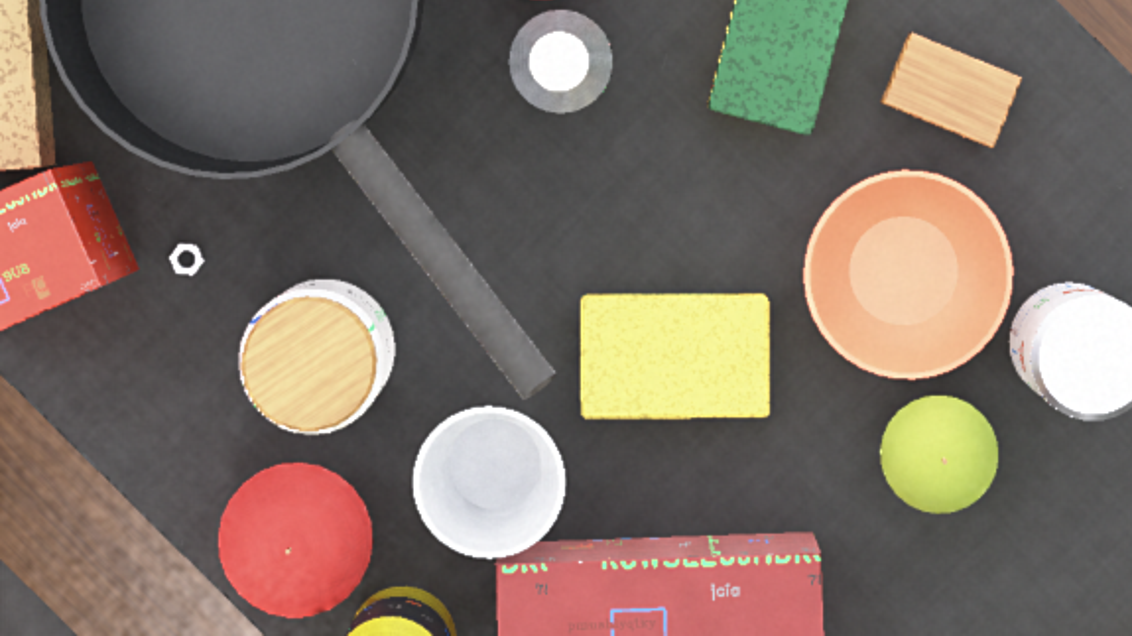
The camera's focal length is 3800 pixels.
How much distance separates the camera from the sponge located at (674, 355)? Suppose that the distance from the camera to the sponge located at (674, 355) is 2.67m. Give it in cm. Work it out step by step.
Depth = 267.0 cm (your figure)
There's nothing to calculate: the depth is 267.0 cm.
